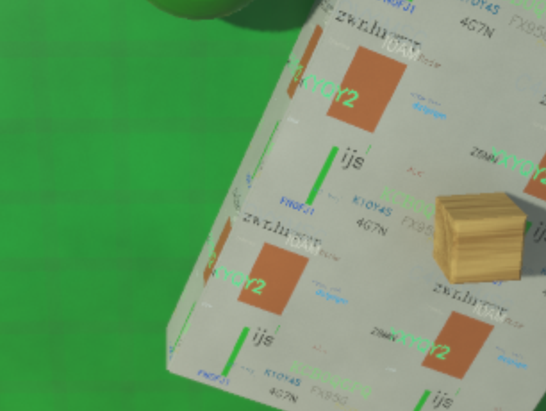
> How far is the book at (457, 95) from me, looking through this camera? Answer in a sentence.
Measured from the camera, the book at (457, 95) is 316 millimetres away.
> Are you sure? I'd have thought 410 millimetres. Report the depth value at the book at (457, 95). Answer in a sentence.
The depth of the book at (457, 95) is 316 millimetres.
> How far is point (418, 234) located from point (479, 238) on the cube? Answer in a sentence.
From point (479, 238) on the cube to point (418, 234) it is 30 millimetres.
